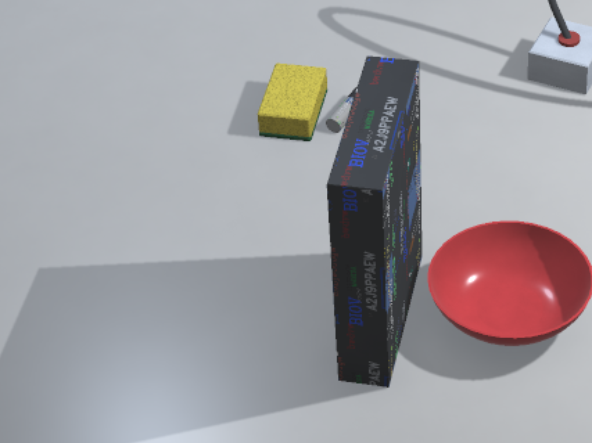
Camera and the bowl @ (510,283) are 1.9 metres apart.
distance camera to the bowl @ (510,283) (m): 1.9
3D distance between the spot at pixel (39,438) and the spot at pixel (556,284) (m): 0.5
